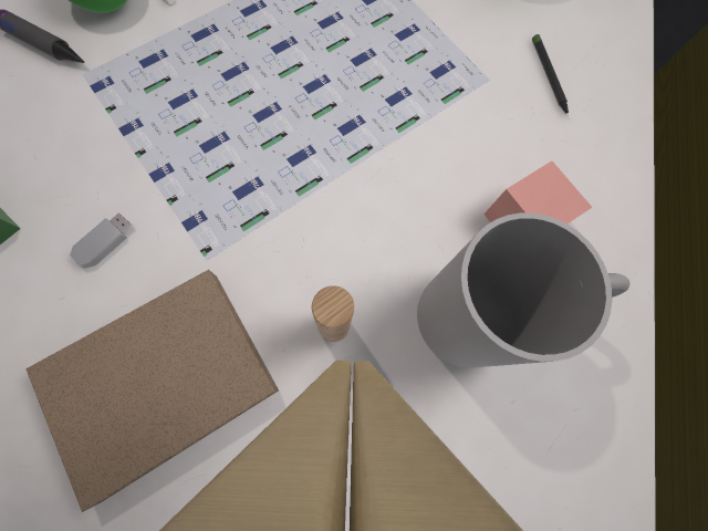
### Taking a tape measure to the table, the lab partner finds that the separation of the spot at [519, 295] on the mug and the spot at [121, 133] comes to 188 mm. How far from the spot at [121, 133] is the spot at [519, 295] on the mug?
188 mm

